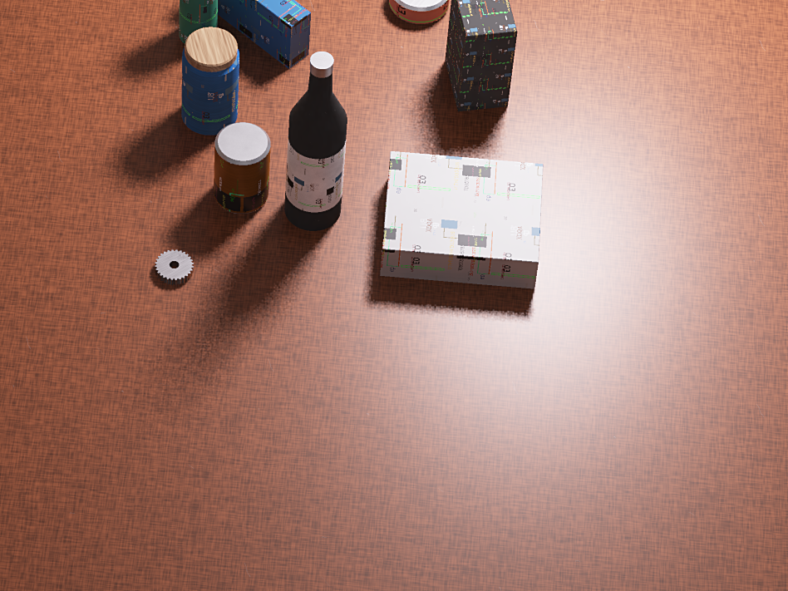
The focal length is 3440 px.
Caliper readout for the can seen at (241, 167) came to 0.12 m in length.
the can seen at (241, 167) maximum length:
0.12 m
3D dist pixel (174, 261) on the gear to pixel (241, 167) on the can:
0.15 m
